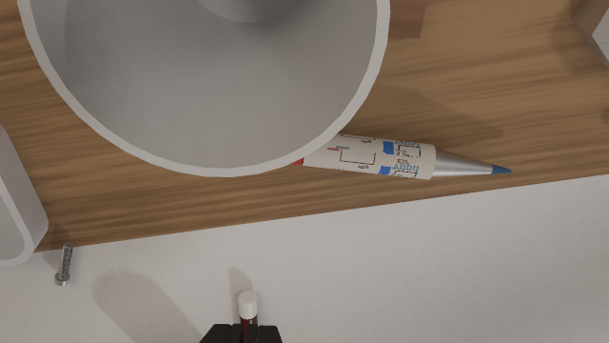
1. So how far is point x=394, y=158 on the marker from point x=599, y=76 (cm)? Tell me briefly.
approx 9.4 centimeters
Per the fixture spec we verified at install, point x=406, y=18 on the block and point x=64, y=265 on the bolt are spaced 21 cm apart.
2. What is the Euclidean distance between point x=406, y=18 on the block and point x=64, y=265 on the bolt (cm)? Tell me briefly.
From what you told me, 21 centimeters.
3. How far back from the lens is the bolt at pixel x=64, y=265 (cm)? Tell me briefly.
That's 27.8 centimeters.
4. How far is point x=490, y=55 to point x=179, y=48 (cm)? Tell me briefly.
I get 12.4 centimeters.
